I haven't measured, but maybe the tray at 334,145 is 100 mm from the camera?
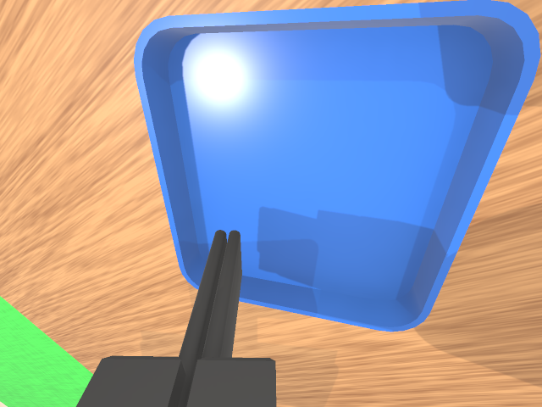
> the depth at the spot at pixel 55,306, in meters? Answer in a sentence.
The depth of the spot at pixel 55,306 is 0.19 metres.
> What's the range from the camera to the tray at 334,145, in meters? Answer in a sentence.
The camera sees the tray at 334,145 at a depth of 0.082 metres.
